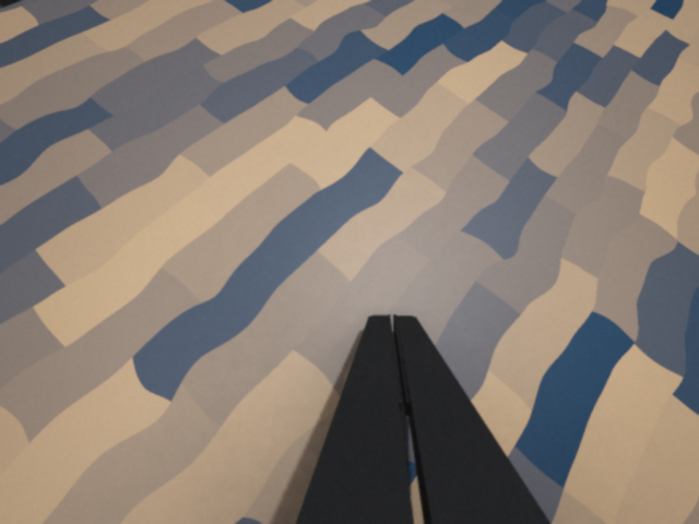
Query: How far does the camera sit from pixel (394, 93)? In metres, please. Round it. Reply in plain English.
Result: Pixel (394, 93) is at a depth of 0.17m.
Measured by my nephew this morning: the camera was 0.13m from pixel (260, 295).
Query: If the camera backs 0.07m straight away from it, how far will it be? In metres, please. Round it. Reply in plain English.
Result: That would be 0.2m.
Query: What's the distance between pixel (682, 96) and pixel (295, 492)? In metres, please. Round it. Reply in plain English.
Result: A string stretched from pixel (682, 96) to pixel (295, 492) would measure 0.3m.
